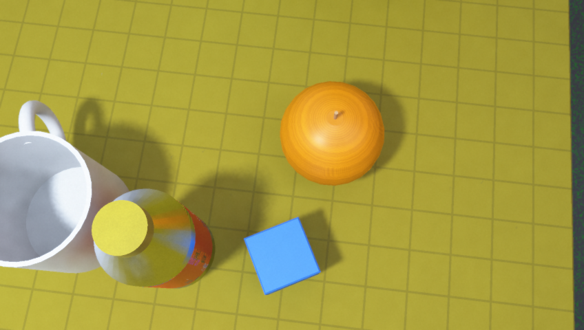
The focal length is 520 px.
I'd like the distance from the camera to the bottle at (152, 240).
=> 11.5 inches
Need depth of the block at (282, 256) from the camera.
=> 14.5 inches
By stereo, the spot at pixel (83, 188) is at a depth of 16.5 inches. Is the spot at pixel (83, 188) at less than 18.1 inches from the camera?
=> yes
